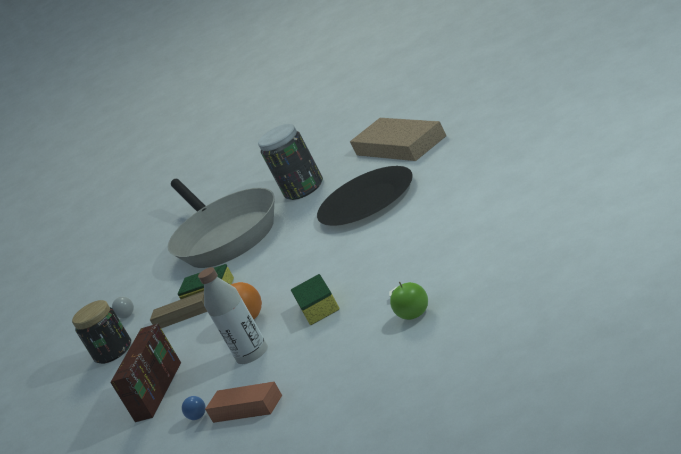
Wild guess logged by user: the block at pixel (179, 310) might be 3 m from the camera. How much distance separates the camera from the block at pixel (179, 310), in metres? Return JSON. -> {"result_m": 3.01}
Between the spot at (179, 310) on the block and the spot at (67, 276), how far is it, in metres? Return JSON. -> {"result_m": 0.55}
